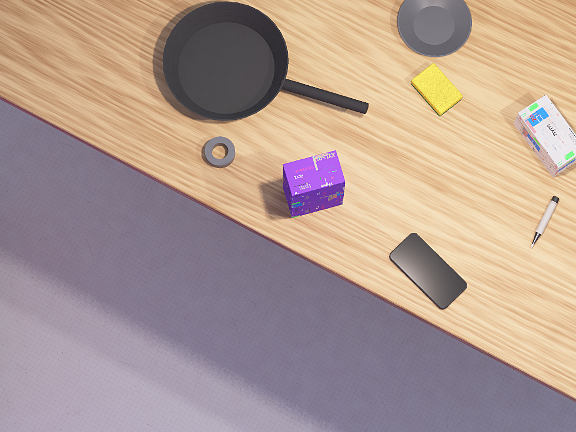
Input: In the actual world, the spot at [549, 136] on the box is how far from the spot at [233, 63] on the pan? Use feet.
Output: about 2 ft
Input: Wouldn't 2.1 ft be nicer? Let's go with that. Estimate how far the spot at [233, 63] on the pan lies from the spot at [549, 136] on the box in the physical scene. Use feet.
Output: about 2 ft
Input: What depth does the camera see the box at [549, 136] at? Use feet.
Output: about 10.6 ft
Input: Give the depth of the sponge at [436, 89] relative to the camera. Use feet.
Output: about 10.8 ft
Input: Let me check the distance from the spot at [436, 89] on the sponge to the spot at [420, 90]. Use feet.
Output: about 0.1 ft
